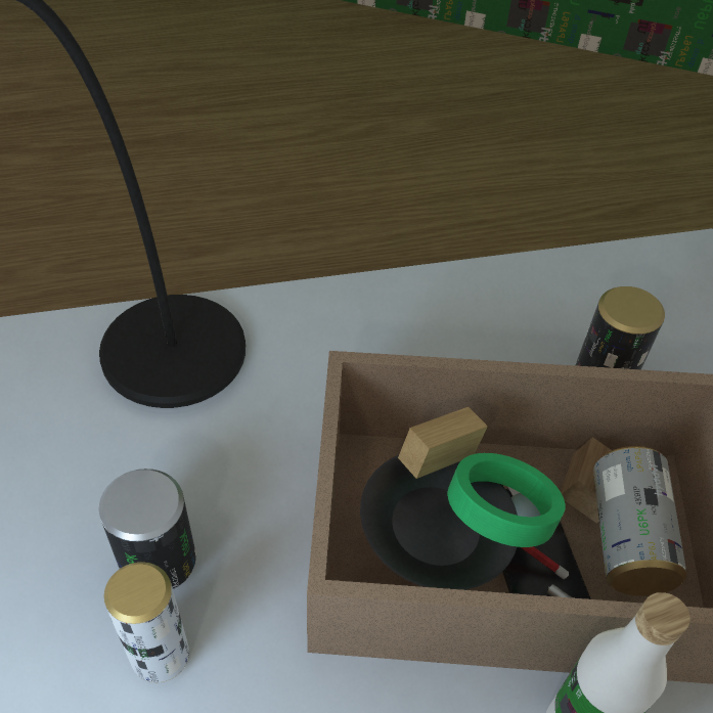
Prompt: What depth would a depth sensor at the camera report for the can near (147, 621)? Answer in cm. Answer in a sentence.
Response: The can near (147, 621) is at a depth of 68.4 cm.

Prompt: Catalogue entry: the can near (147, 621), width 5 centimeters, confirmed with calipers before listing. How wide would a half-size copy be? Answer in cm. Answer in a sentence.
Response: That comes to 2.5 cm.

